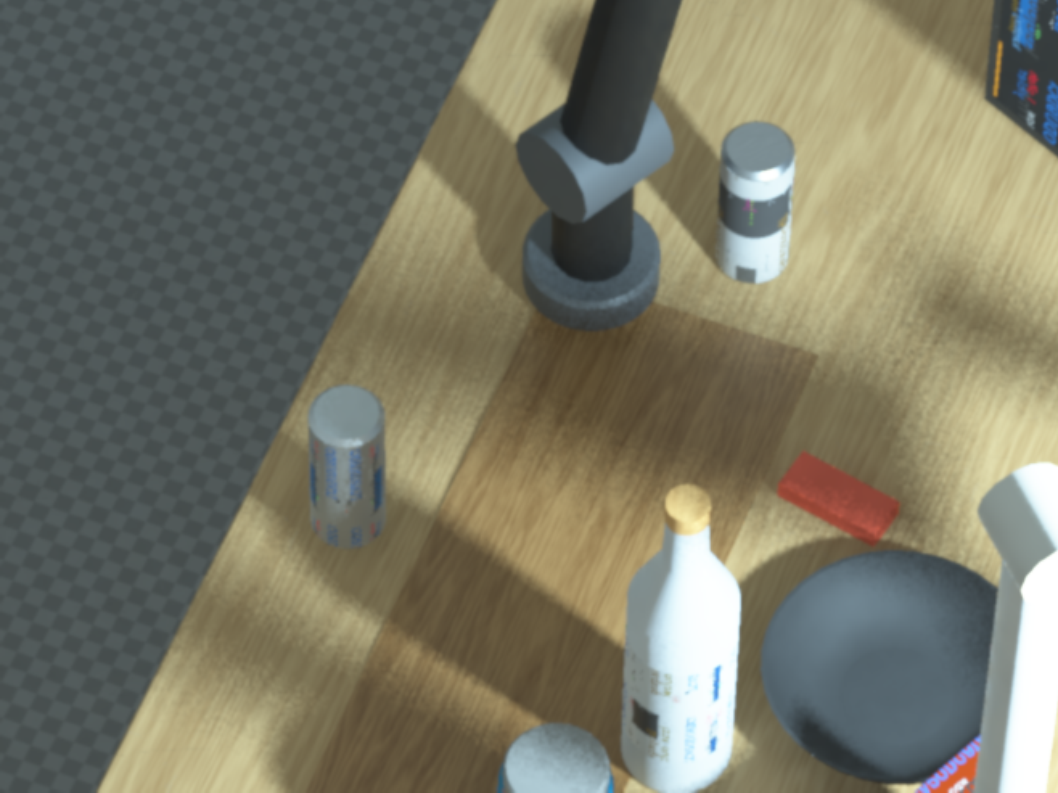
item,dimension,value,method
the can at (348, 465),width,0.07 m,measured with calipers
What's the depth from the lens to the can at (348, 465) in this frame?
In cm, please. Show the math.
Real size ~ 7.0 cm (from the question)
Edges: (309, 466), (385, 466)
Size in the image = 385 - 309 = 76 px
Focal length ~ 7360 px
Depth = focal length * real size / size in the image = 7360 * 7.0 / 76 = 677.9 cm
